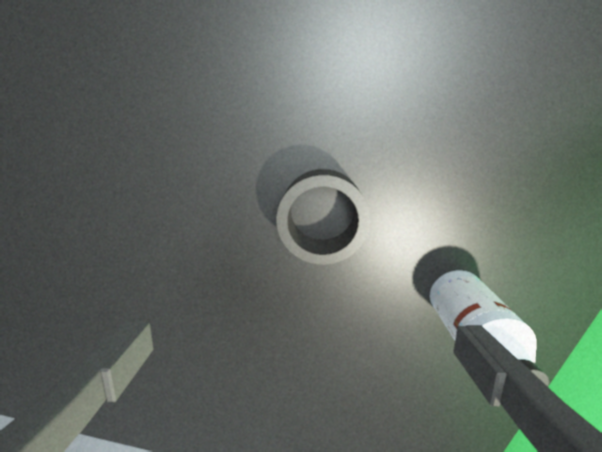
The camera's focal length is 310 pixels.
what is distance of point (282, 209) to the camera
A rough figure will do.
roughly 0.32 metres
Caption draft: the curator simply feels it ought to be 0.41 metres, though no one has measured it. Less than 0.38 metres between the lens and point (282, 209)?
yep
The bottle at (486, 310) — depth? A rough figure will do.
roughly 0.31 metres
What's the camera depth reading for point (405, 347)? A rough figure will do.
roughly 0.43 metres
